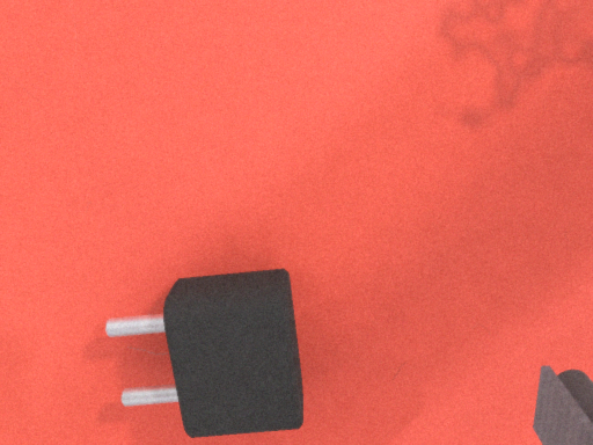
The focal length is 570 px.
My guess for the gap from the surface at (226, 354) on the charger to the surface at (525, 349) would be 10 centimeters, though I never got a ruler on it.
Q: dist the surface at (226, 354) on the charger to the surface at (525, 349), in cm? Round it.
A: A straight line from the surface at (226, 354) on the charger to the surface at (525, 349) would be 8 centimeters long.
